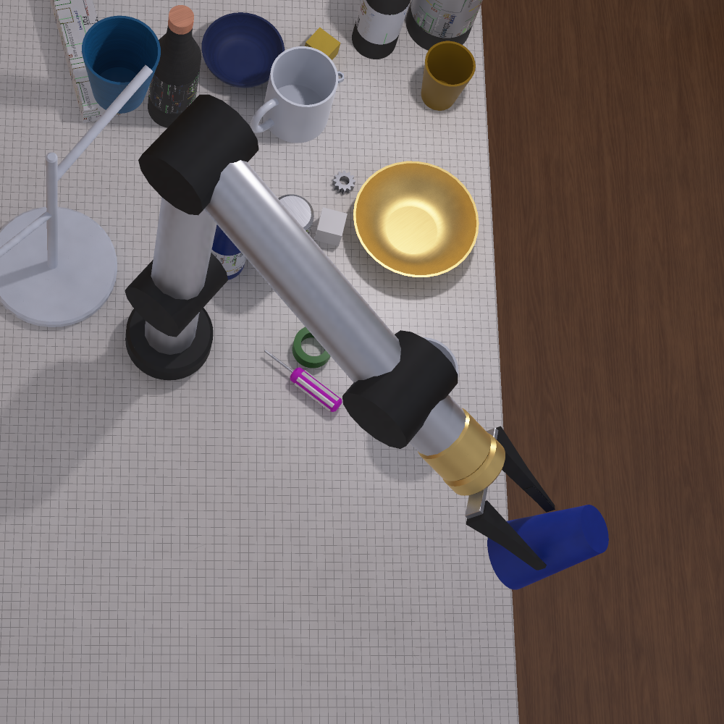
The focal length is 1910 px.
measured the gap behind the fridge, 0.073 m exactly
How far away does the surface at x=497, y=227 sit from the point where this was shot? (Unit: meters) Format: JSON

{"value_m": 3.18}

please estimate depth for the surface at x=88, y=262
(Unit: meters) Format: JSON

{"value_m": 2.37}

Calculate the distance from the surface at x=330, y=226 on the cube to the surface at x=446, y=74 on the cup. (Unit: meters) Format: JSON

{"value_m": 0.28}

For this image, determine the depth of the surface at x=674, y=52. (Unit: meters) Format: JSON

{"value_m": 3.35}

